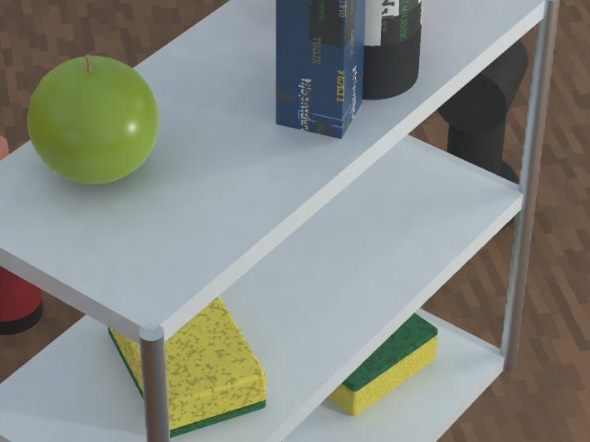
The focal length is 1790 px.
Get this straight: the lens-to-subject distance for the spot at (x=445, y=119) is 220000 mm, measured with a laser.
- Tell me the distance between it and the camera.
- About 1449 mm, going by the photo. Is 220000 mm a typo?
